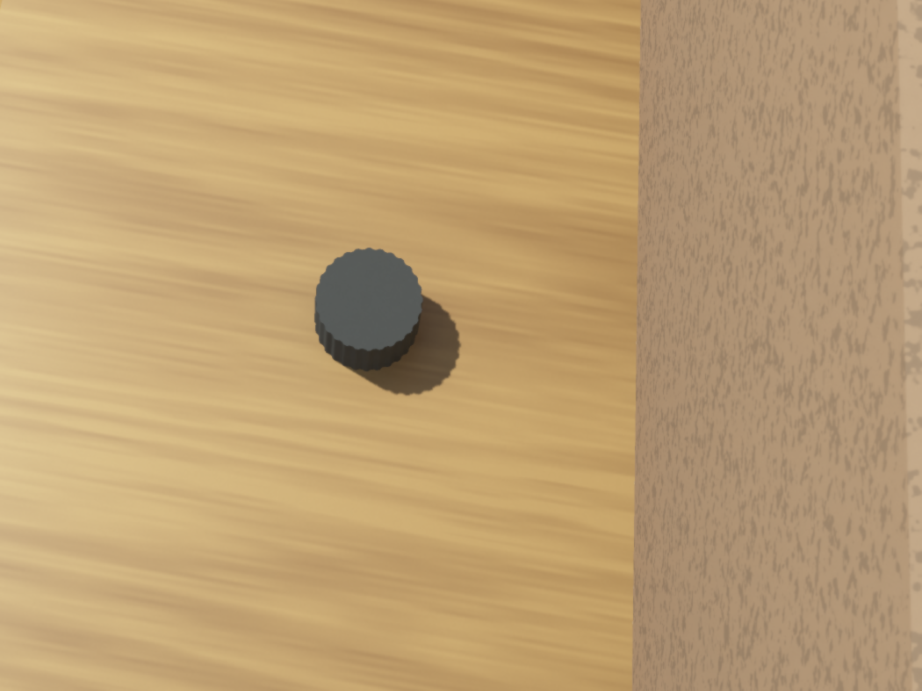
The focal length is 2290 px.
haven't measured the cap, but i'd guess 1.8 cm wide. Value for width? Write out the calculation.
Distance from the camera ≈ 36.8 cm
Edge pixels: (315, 304), (420, 314)
Apparent size = √((420 - 315)² + (314 - 304)²) = 105 px
Physical size = distance from the camera × apparent size / focal length = 36.8 × 105 / 2290 = 1.7 cm
